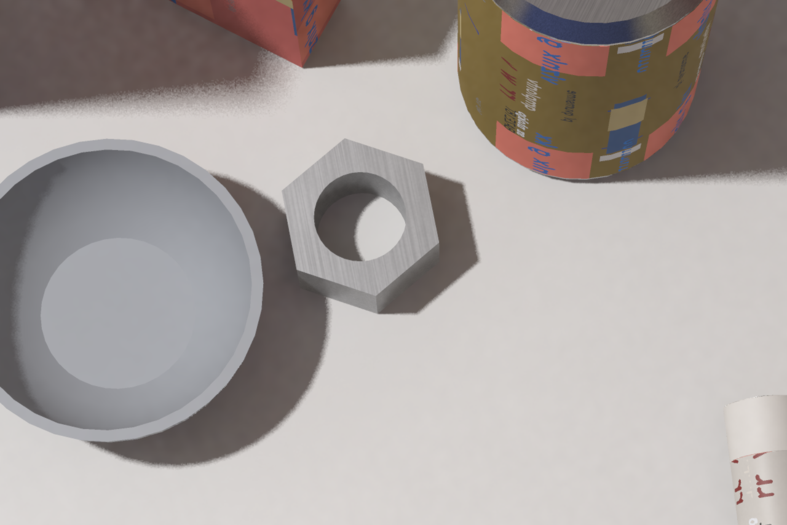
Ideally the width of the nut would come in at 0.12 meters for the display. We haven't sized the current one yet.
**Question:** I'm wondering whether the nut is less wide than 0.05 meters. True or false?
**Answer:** True.

